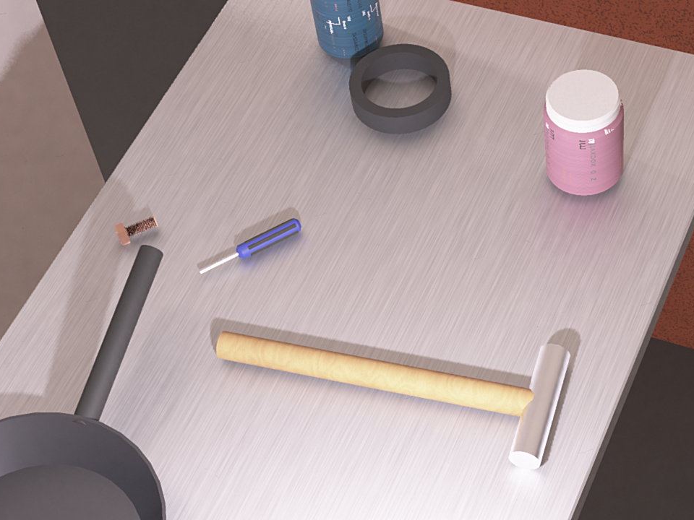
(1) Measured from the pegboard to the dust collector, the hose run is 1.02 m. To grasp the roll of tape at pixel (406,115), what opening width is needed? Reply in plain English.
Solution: The roll of tape at pixel (406,115) measures 0.1 m across.
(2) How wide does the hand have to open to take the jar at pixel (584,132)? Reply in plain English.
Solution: The width across the jar at pixel (584,132) works out to 0.07 m.
